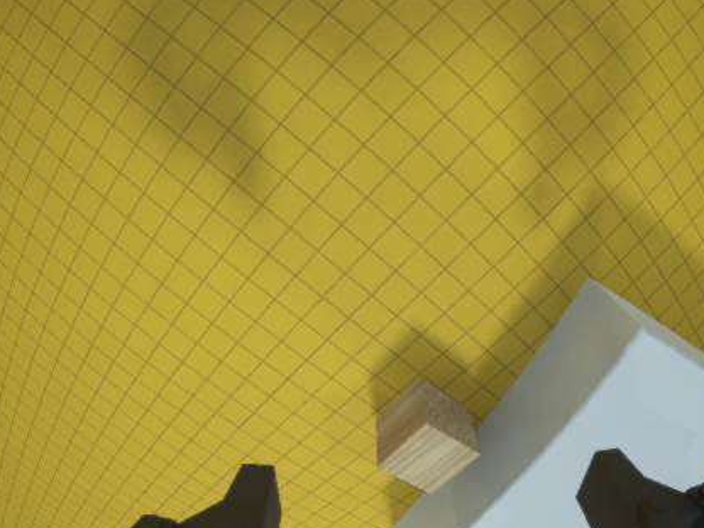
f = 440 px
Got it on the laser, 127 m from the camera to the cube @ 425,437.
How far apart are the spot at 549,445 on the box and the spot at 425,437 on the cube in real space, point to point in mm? About 38 millimeters.
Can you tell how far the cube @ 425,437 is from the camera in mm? About 127 millimeters, going by the photo. Is 127 m a typo?
